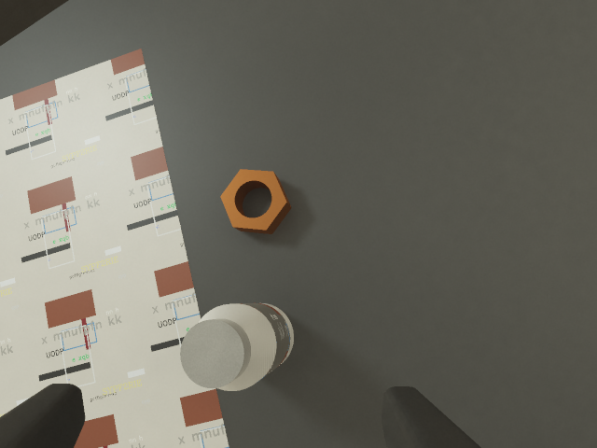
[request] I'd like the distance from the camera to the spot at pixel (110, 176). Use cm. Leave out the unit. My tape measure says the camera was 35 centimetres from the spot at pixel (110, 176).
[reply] 35
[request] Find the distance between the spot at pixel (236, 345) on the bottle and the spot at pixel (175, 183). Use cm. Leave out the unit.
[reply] 16.5
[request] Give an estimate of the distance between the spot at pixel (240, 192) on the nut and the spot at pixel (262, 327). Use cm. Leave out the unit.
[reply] 10.9
